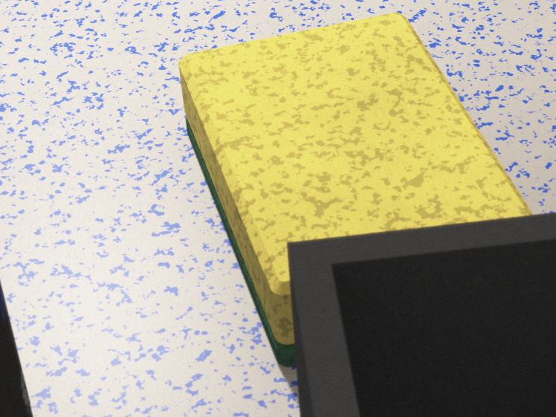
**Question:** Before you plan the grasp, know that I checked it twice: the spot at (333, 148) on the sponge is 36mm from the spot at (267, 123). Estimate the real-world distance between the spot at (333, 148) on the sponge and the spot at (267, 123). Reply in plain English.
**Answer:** The stated value is 36mm.

